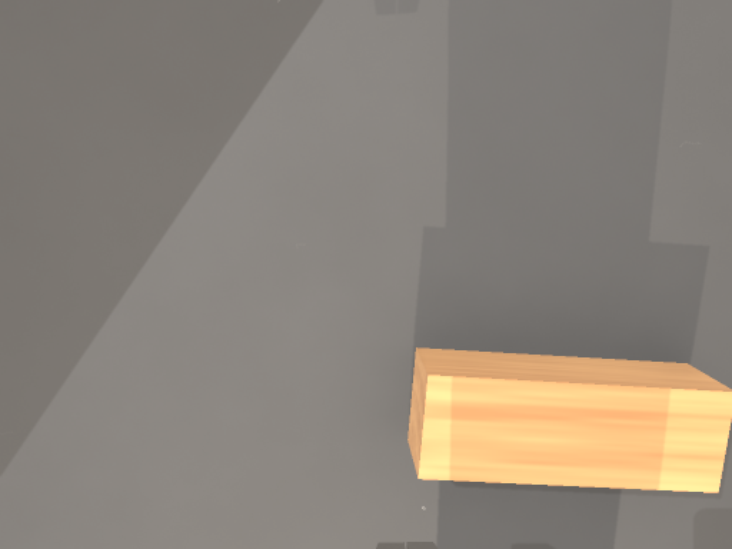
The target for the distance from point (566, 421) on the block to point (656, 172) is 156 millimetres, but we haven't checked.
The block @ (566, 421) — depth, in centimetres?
24.3 centimetres
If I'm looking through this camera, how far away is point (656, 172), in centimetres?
26.4 centimetres
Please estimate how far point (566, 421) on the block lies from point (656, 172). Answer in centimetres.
10.4 centimetres
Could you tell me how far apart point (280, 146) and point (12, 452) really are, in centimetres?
16.4 centimetres
